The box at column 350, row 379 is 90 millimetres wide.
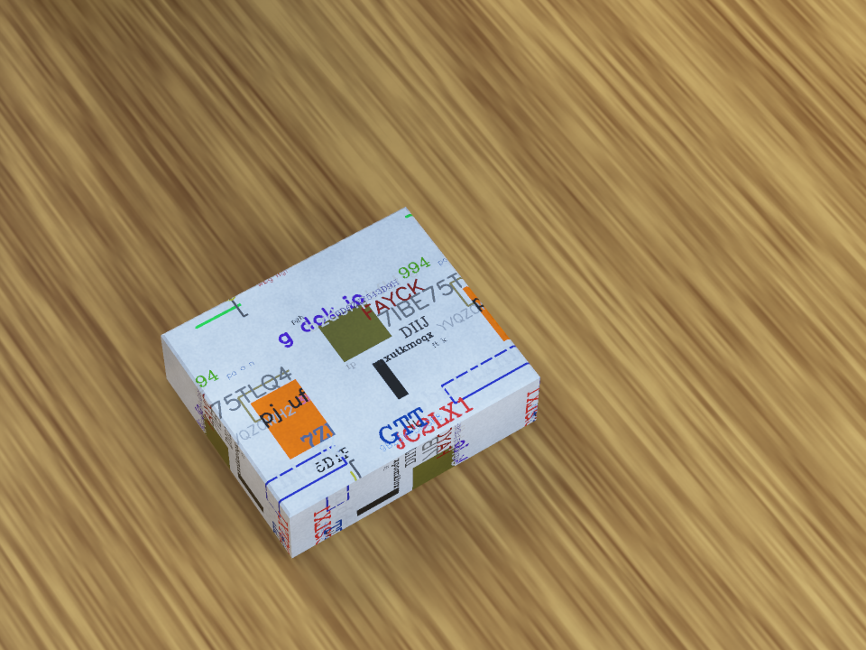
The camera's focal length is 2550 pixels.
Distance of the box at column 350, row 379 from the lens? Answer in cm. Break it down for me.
Real size = 9.0 cm (given)
Edges: (217, 451), (481, 302)
Apparent size = sqrt((481 - 217)^2 + (451 - 302)^2) = 303 px
Depth = focal length * real size / apparent size = 2550 * 9.0 / 303 = 75.7 cm
